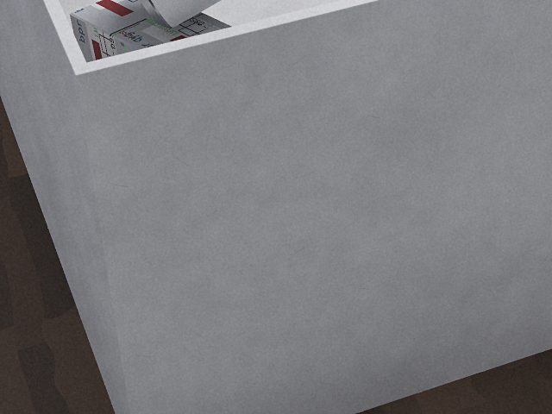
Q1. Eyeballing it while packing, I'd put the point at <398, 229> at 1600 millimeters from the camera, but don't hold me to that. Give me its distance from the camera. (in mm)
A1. 486 millimeters

